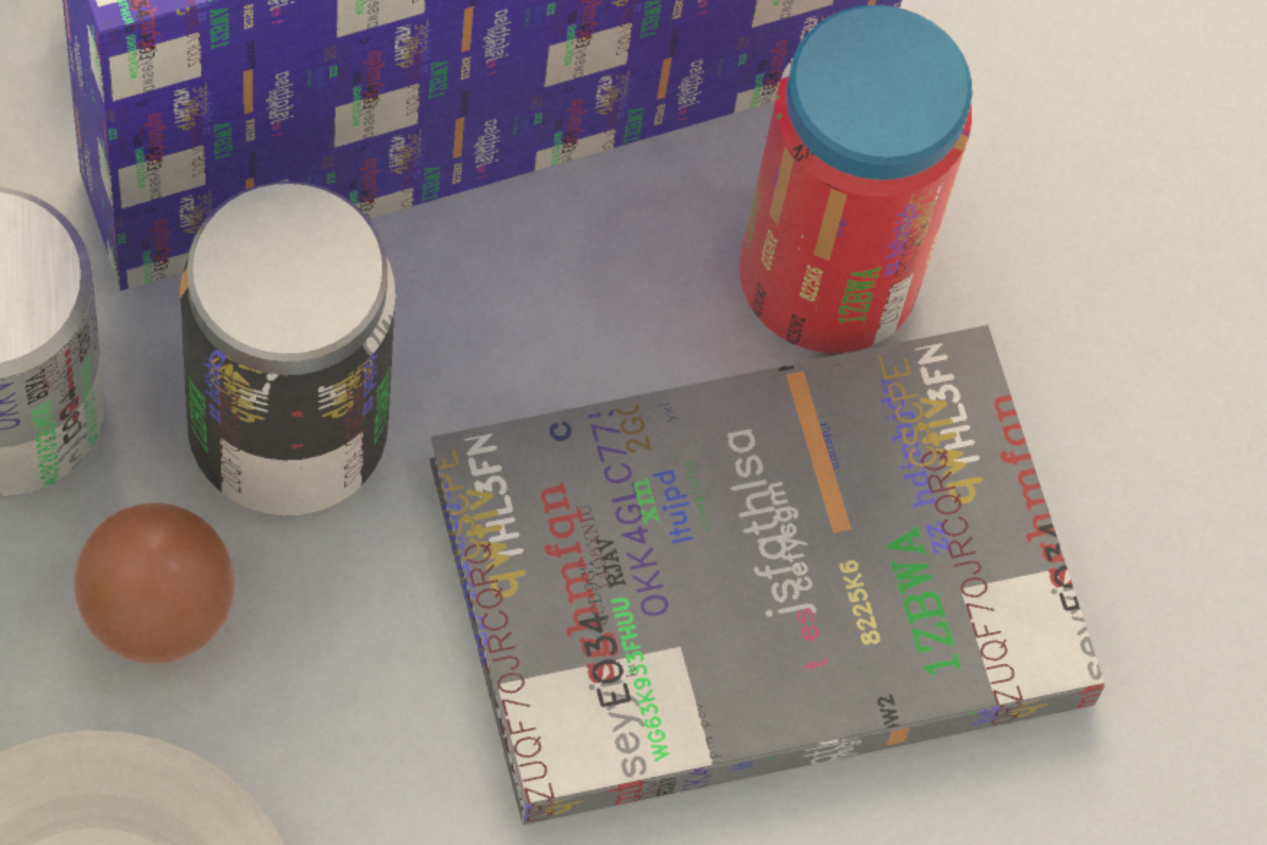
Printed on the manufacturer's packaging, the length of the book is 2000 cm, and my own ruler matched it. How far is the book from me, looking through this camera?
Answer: about 143 cm
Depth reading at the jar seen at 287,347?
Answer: about 135 cm
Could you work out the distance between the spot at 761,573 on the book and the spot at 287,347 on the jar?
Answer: about 21 cm
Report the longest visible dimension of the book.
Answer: That 2000 cm doesn't fit this picture. I'd estimate 21 cm.
